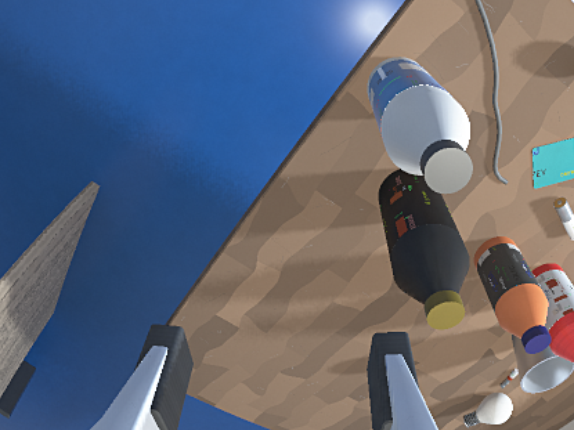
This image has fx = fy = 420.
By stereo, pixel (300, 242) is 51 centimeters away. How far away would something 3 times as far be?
153 centimeters

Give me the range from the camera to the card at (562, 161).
42.1 centimeters

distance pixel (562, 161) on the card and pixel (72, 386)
254.8 centimeters

